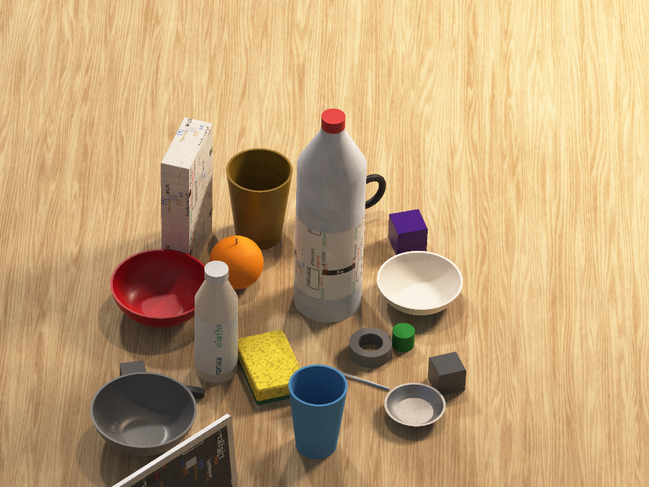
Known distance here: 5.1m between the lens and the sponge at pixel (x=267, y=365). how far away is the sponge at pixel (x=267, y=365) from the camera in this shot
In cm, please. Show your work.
Distance = 510.0 cm (your figure)
So the depth is 510.0 cm.
